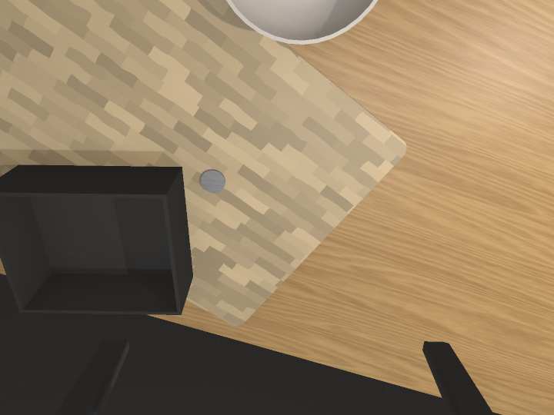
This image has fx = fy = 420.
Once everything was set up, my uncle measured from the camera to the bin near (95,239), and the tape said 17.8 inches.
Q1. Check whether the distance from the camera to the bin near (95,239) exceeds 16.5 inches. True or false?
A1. True.

